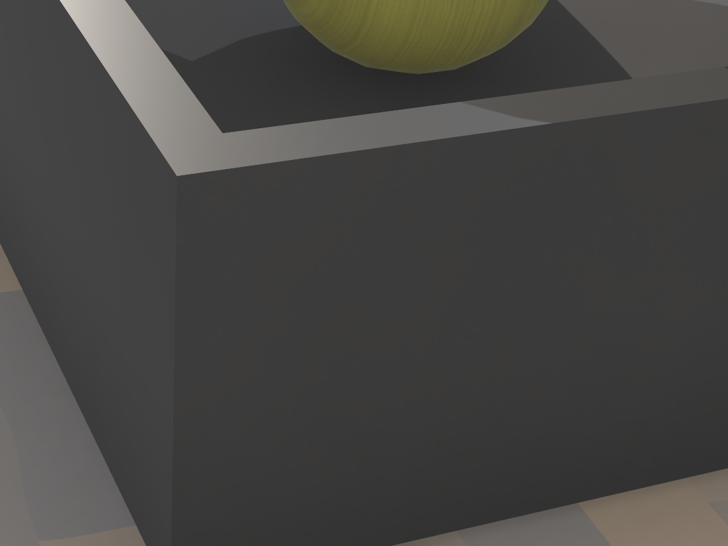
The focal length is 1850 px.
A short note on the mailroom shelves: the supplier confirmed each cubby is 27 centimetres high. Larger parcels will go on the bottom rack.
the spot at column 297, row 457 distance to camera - 28.5 centimetres
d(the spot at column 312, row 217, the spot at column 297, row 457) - 4.3 centimetres
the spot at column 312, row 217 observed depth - 26.2 centimetres
